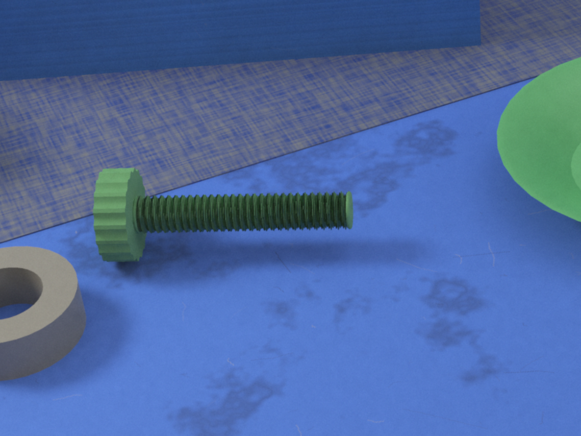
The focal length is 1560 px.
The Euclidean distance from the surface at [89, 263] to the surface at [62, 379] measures 7 centimeters.
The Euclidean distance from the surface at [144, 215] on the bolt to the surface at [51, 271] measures 4.5 centimeters.
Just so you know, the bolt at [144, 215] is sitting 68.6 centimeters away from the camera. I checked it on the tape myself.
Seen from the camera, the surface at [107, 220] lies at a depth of 67.5 centimeters.
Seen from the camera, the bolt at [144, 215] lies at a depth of 68.6 centimeters.
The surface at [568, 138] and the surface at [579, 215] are 8 centimeters apart.
